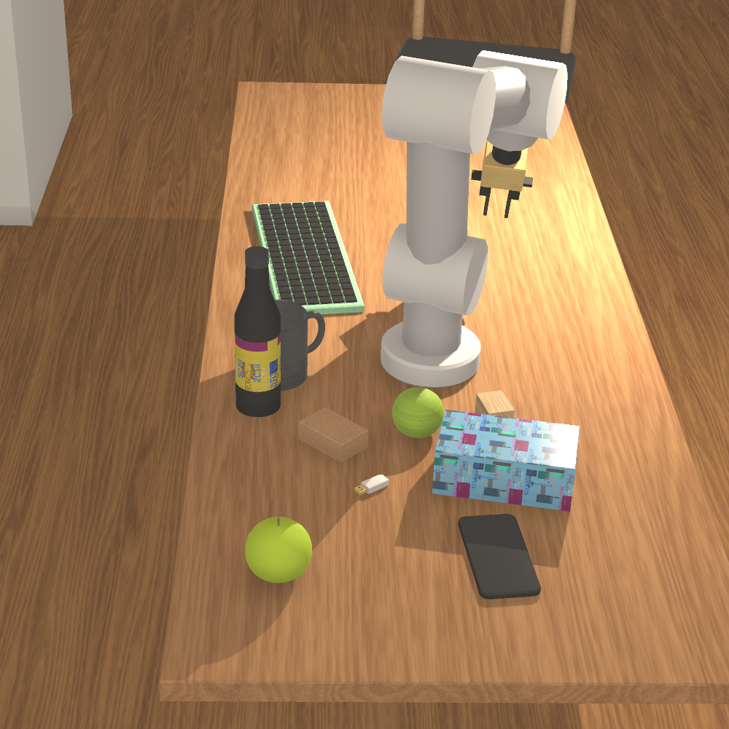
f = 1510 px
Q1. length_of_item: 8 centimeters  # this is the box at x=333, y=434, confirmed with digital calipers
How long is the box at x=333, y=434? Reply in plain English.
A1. It's 8 centimeters long.

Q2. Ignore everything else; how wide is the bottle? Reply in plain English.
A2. 5 centimeters wide.

